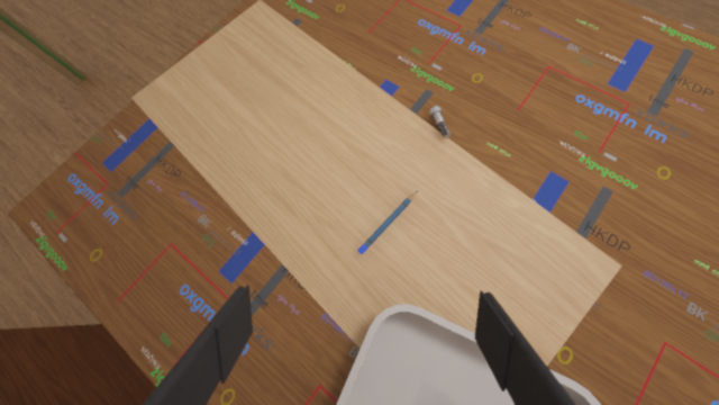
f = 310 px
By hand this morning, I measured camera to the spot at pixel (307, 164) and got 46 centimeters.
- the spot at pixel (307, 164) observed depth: 46 centimeters.
